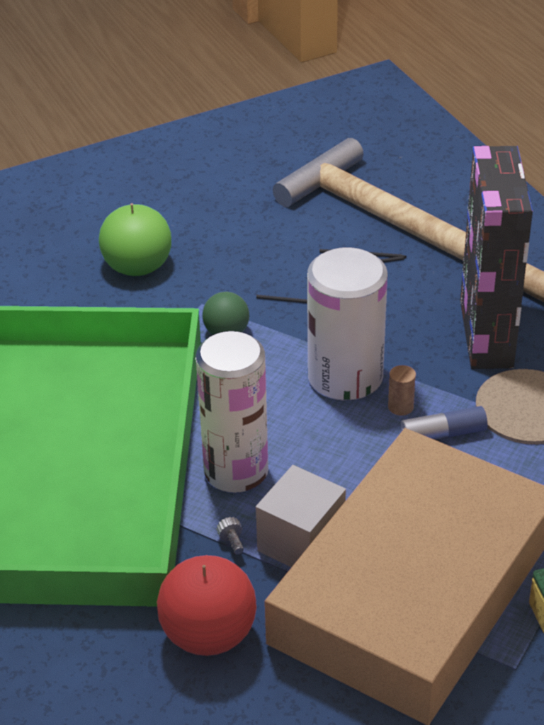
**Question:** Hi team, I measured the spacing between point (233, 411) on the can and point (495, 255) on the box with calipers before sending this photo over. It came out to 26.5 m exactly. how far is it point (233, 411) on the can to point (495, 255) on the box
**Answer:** It looks closer to 26.5 cm, so I'd double-check that 26.5 m.

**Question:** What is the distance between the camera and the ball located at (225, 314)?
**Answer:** 132.4 cm

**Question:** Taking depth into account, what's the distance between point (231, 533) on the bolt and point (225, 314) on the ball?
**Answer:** 24 cm

